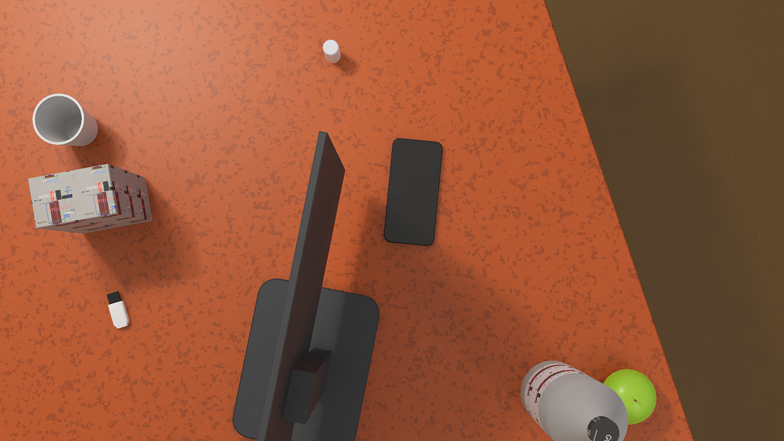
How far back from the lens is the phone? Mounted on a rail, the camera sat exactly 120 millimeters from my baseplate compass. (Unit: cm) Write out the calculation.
Actual size: about 6.9 cm
Edge pixels: (388, 189), (438, 194)
Apparent size = sqrt((438 - 388)^2 + (194 - 189)^2) = 50 px
Focal length: about 920 px
Distance from the camera = focal length * actual size / apparent size = 920 * 6.9 / 50 = 127.0 cm
